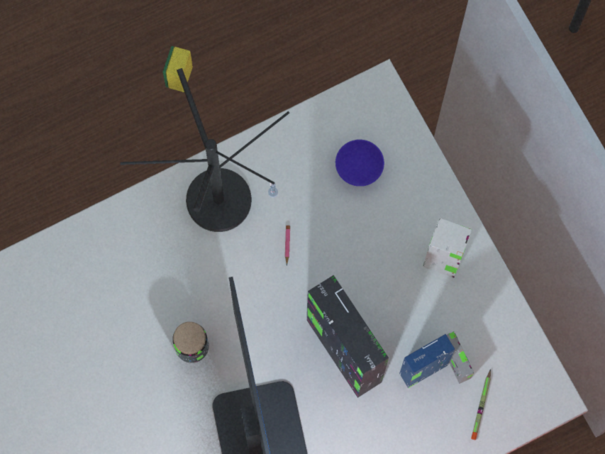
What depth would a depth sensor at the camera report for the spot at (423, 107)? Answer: Approx. 4.82 metres
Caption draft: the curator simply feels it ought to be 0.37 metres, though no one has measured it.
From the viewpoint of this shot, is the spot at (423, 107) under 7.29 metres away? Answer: Yes
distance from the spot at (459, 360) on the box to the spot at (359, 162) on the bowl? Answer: Approx. 0.48 metres
